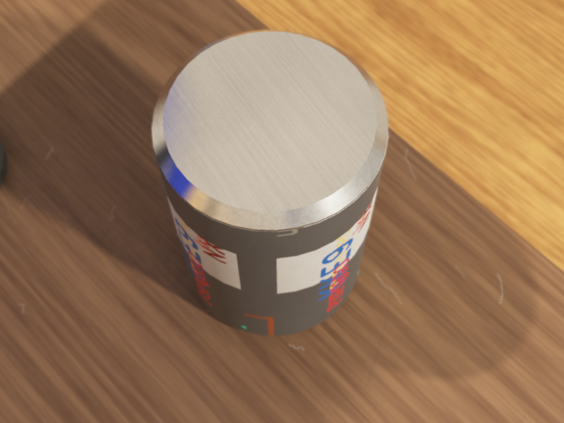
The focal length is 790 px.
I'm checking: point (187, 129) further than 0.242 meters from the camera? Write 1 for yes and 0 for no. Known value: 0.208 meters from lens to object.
0

